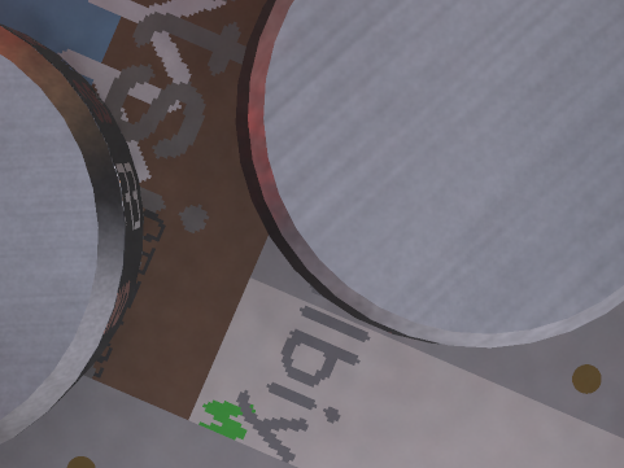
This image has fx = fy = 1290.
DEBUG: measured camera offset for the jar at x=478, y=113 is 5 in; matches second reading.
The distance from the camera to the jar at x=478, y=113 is 5 in.
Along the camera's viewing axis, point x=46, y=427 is 8 in out.
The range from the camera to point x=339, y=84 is 5 in.
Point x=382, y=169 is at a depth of 5 in.
